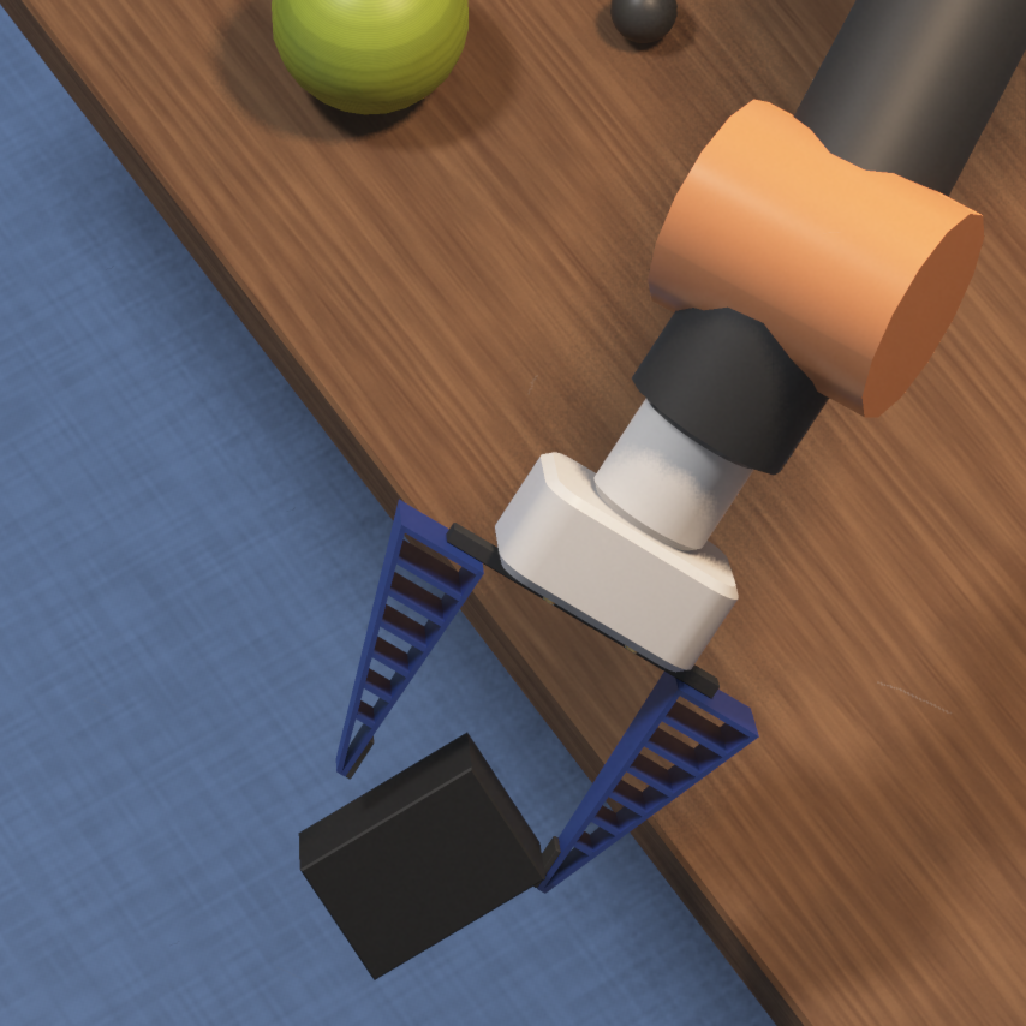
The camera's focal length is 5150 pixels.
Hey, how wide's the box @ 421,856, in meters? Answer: 0.08 m
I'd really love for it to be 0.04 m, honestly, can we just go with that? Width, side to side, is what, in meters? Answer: 0.08 m
